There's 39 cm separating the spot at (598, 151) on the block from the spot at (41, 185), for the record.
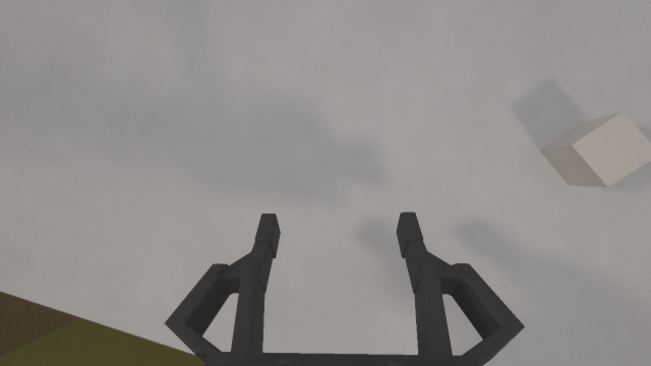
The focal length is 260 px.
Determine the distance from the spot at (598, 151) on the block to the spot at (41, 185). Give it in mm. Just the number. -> 390
